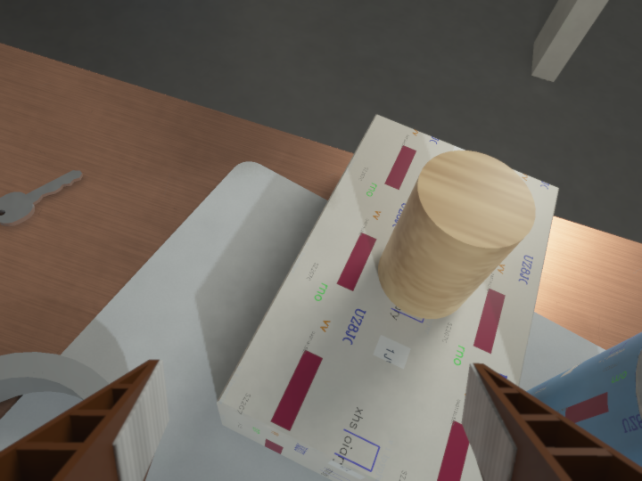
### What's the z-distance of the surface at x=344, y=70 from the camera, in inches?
57.8 inches

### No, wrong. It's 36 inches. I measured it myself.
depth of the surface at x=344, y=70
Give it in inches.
36 inches

